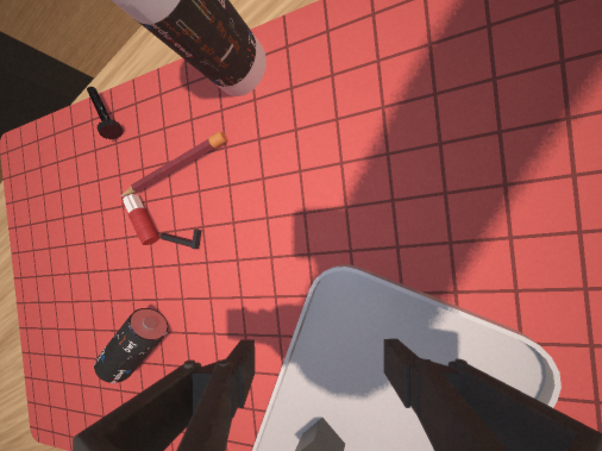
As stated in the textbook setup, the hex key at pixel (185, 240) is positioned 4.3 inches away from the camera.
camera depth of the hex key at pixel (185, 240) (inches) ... 4.3
